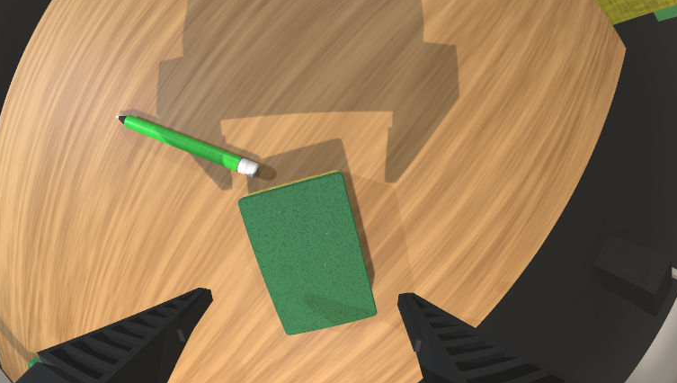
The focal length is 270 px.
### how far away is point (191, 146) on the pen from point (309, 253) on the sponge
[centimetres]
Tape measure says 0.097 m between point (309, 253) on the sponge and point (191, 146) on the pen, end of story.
9.7

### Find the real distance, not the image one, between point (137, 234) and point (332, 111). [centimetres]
16.7

